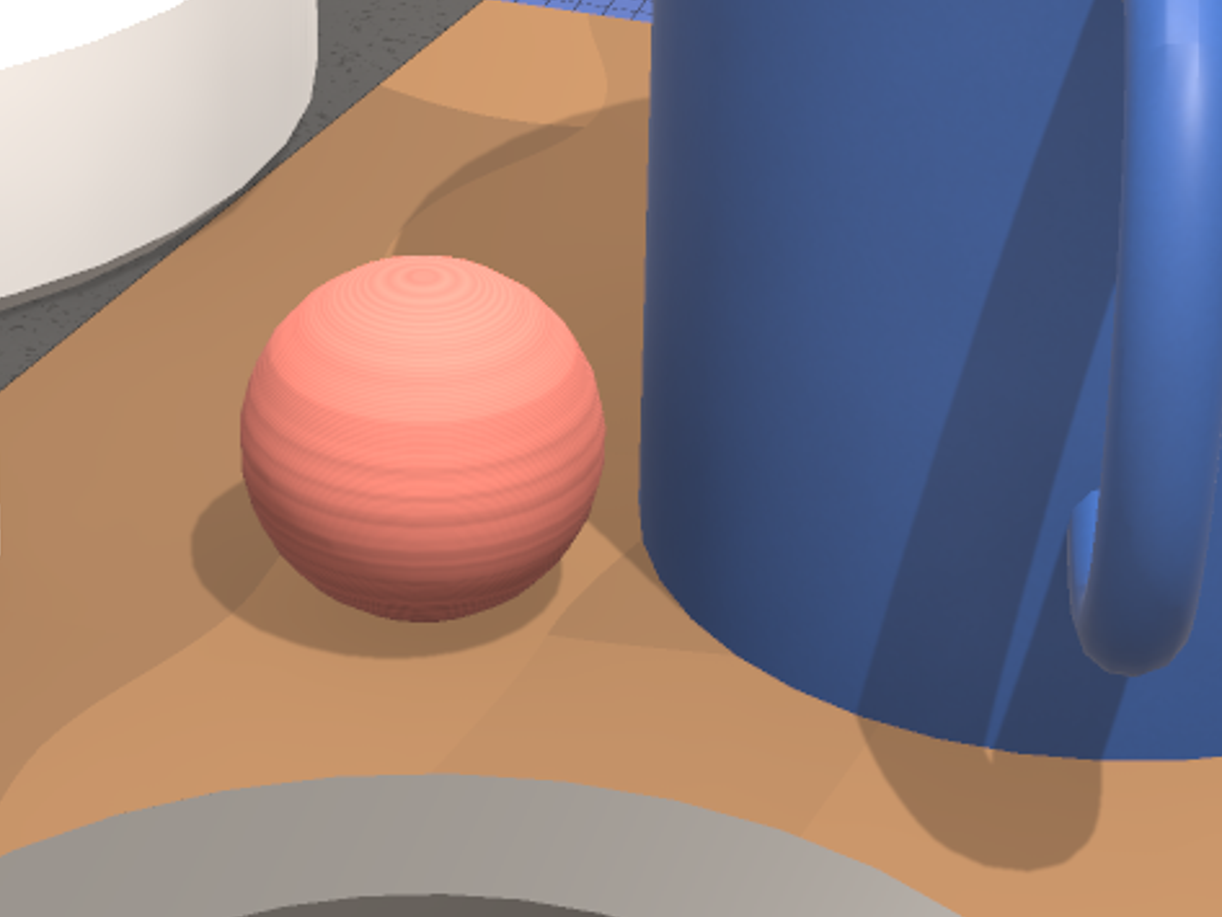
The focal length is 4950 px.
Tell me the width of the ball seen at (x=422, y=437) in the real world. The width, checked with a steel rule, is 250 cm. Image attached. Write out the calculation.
250 cm can't be right, so I'll go by the picture.
Depth ≈ 47.8 cm
Edge pixels: (241, 439), (603, 439)
Apparent size = 603 − 241 = 362 px
Real size = depth × apparent size / focal length = 47.8 × 362 / 4950 = 3.5 cm
